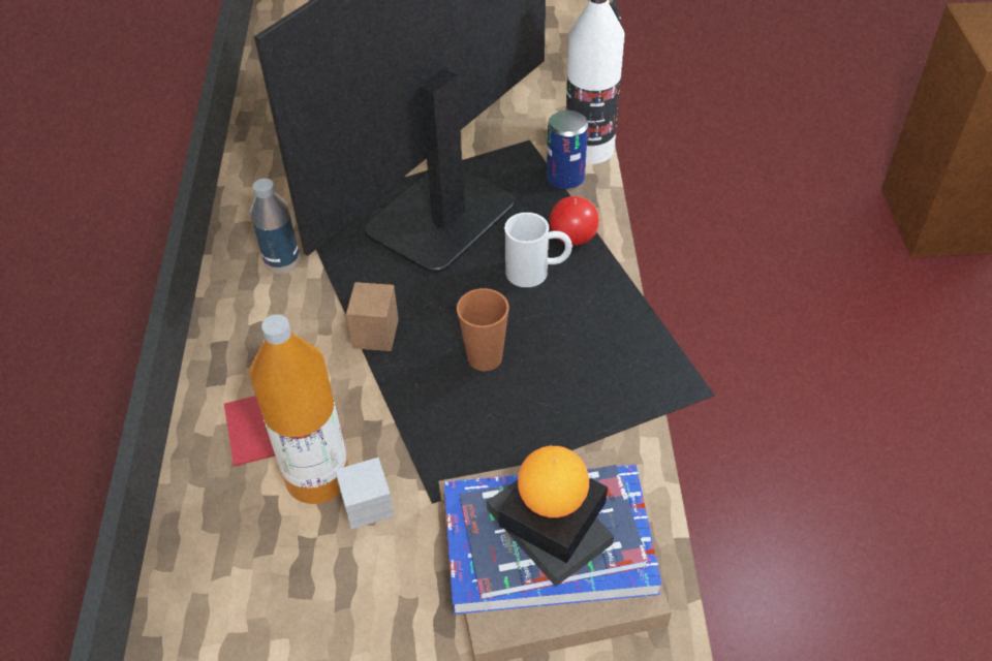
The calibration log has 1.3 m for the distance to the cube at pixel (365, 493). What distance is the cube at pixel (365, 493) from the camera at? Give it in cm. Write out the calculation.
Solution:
Distance from the camera ~ 130.0 cm (your figure)
No estimate is needed, so the answer is 130.0 cm.
